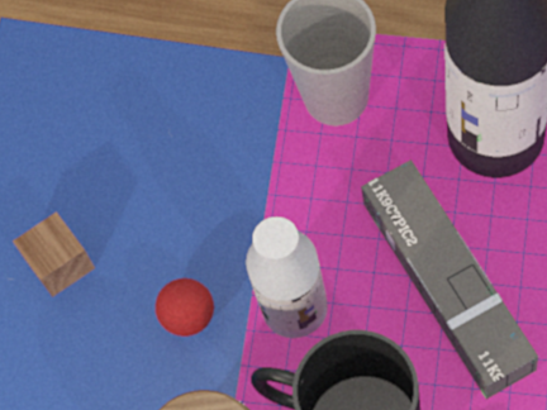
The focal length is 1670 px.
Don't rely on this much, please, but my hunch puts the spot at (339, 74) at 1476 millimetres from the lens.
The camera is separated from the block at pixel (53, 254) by 1238 millimetres.
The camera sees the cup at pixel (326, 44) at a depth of 1282 millimetres.
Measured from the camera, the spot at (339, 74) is 1200 millimetres away.
